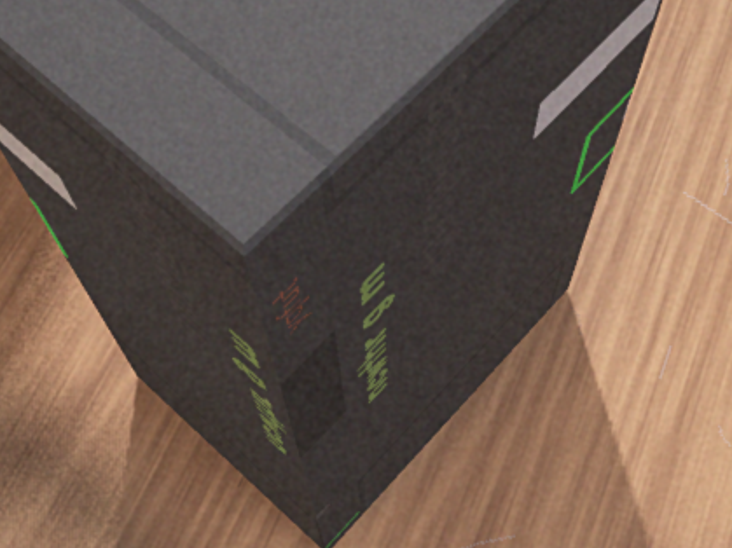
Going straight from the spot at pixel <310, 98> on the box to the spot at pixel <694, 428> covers 183 millimetres.
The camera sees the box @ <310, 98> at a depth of 131 millimetres.
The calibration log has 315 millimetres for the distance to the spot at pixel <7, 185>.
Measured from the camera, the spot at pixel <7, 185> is 315 millimetres away.
